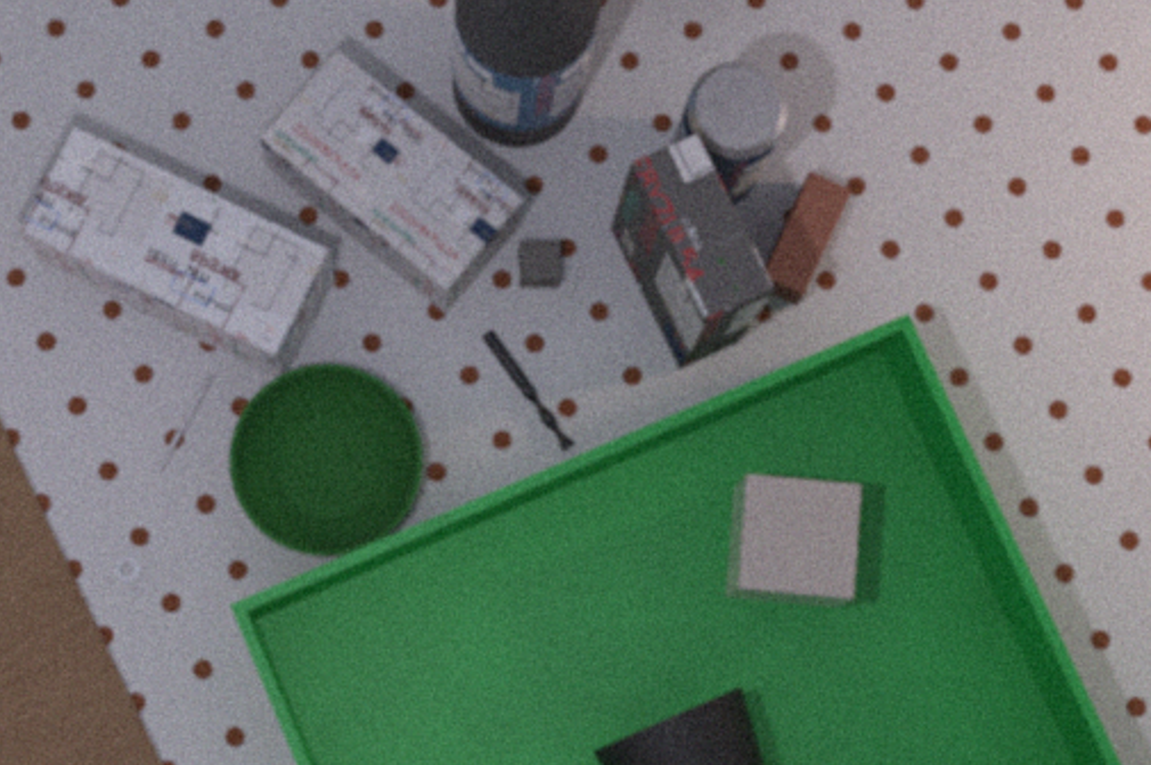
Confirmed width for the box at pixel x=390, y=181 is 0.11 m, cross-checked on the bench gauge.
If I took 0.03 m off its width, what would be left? 0.08 m
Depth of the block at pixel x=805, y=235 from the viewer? ~2.09 m
